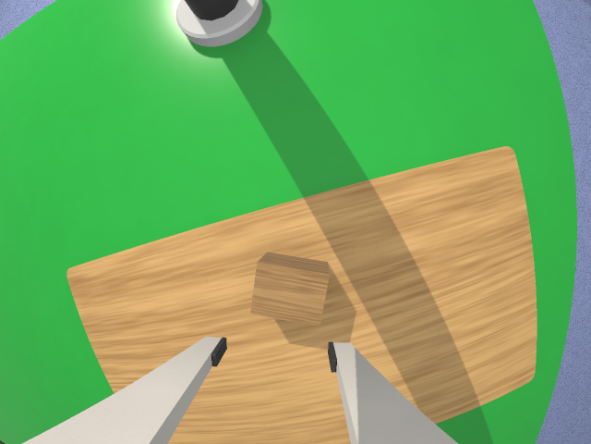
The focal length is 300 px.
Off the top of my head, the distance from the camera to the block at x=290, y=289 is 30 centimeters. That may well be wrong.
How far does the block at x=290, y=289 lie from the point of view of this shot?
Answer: 22.6 centimeters
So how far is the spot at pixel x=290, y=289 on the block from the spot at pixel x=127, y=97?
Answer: 26.3 centimeters
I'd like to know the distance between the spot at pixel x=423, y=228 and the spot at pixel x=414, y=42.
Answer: 18.8 centimeters
